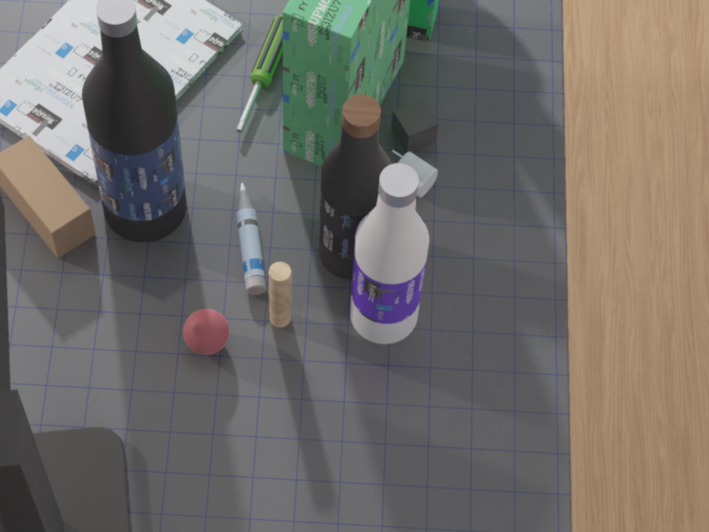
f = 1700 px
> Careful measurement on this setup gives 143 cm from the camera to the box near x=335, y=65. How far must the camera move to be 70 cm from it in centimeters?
73 cm.
